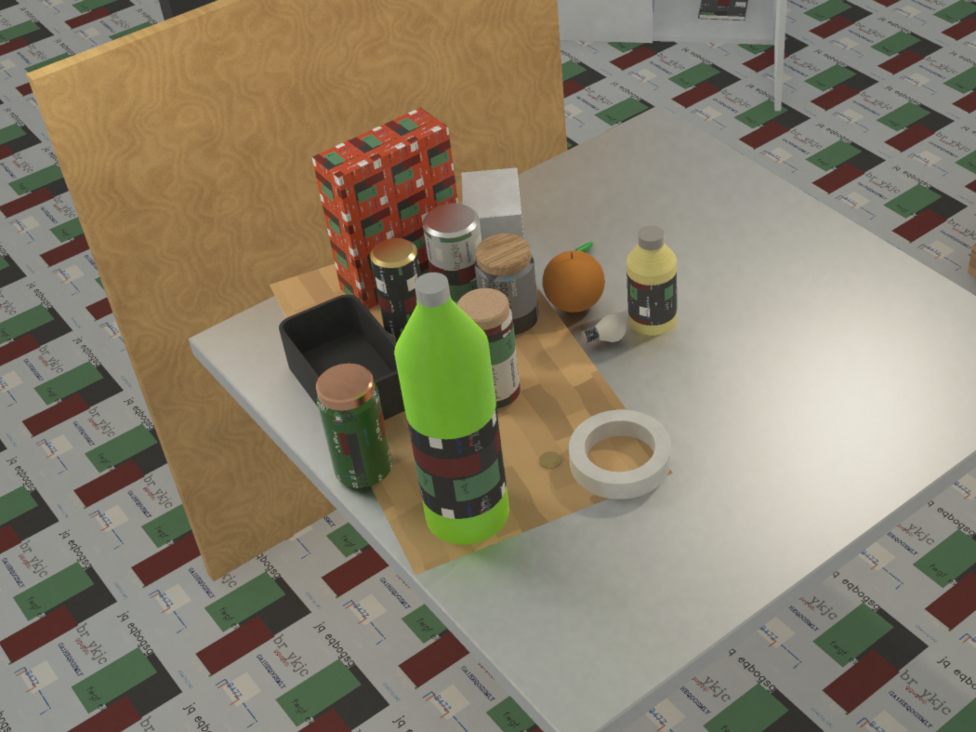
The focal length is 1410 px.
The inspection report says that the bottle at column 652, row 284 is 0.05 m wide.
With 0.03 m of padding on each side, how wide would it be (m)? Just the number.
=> 0.11
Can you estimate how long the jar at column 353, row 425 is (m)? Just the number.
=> 0.12
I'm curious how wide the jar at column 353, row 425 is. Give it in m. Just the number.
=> 0.05
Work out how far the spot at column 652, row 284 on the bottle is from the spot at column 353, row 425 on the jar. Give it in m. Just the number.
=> 0.34
